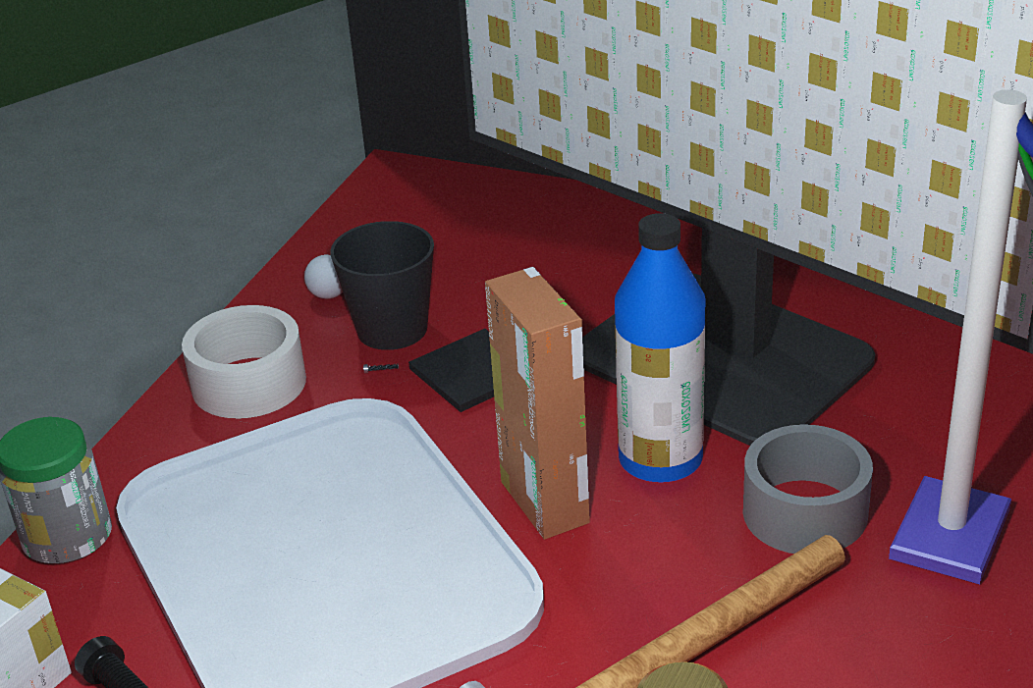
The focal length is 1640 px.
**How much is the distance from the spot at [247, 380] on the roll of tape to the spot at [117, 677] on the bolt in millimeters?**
316

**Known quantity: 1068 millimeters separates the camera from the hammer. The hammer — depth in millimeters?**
1068

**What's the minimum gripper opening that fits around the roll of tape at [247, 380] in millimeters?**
92

